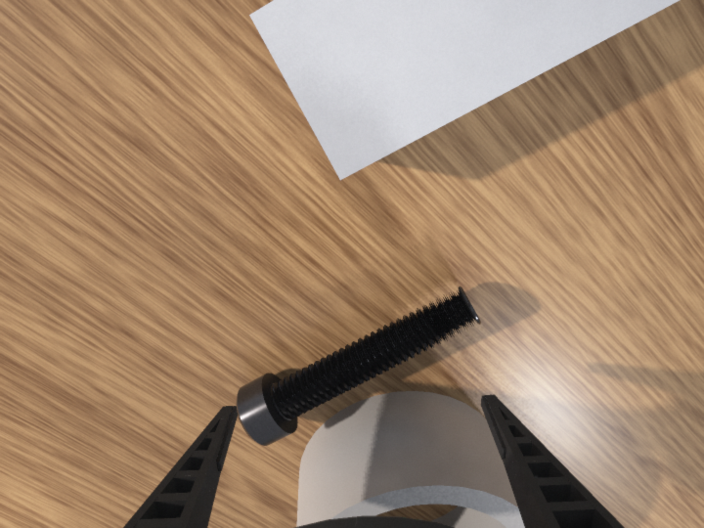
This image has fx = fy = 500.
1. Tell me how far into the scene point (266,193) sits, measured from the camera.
16.9 centimeters
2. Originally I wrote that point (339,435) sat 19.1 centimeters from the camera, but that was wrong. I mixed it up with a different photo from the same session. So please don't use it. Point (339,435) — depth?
19.9 centimeters
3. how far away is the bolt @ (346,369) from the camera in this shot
18 centimeters
